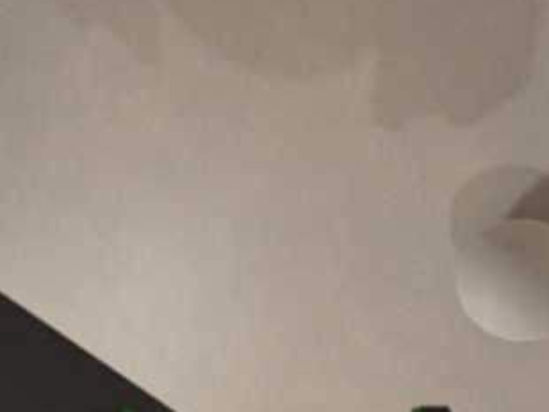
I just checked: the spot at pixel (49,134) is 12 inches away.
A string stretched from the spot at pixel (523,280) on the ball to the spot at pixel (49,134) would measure 9 inches.
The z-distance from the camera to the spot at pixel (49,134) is 12 inches.
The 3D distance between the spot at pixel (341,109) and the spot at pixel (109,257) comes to 6 inches.
